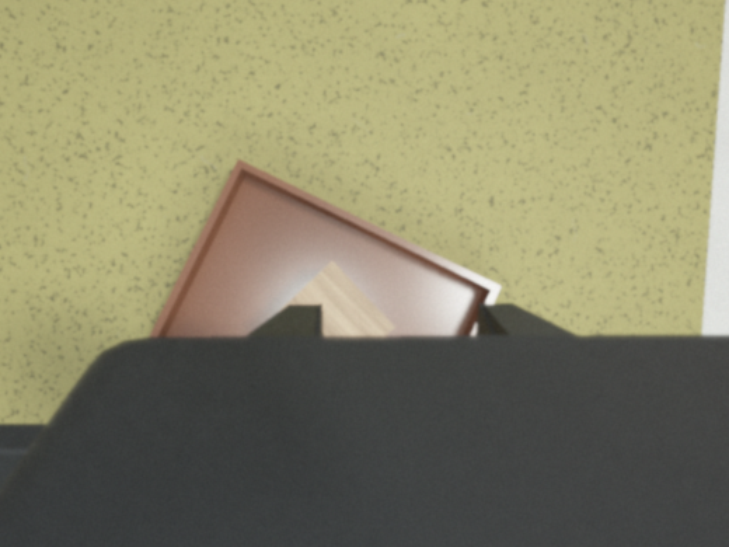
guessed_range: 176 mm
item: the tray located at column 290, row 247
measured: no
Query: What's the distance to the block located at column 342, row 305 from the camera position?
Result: About 231 mm
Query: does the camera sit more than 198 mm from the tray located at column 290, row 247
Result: Yes
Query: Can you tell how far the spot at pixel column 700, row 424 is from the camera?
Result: About 51 mm
